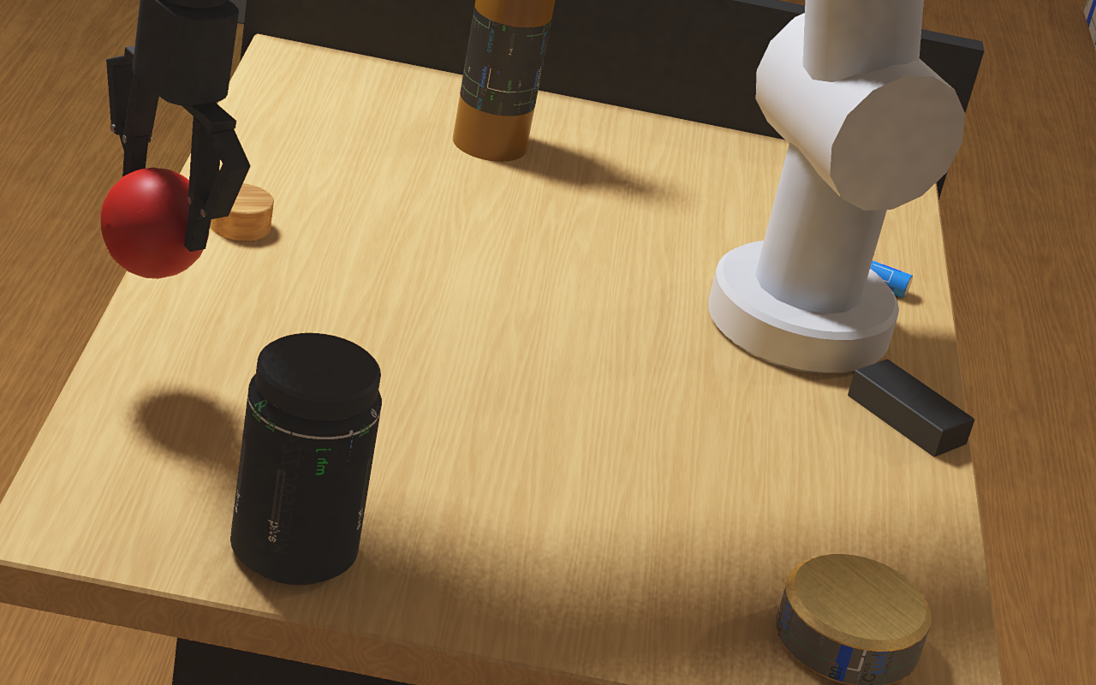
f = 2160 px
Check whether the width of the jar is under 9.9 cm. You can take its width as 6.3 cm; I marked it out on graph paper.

yep

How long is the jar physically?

~12.4 cm

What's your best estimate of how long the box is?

~7.7 cm

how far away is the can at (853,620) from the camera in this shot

~106.8 cm

